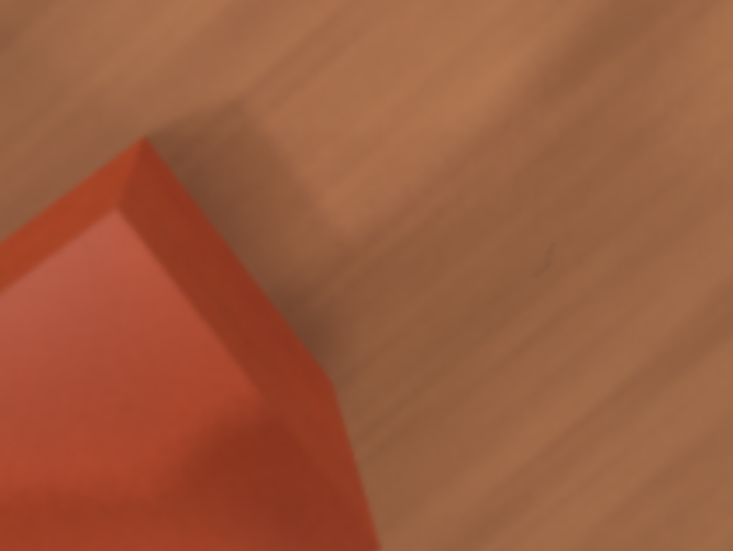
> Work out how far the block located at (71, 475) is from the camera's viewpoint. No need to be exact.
roughly 4 in
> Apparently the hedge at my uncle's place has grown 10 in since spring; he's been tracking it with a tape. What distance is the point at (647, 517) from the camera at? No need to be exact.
roughly 7 in
